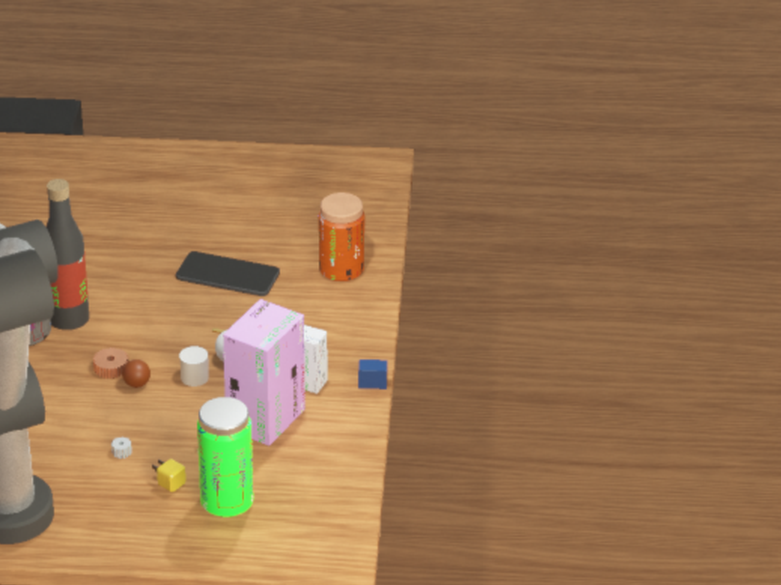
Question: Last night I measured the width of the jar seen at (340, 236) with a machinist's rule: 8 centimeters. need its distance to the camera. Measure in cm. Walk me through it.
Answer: Actual span = 8.0 cm (your figure)
Opposite edges: (319, 236), (363, 236)
Span in the image = 363 − 319 = 44 px
Focal length ≈ 2540 px
Distance = focal length × actual span ÷ span in the image = 2540 × 8.0 ÷ 44 = 461.8 cm
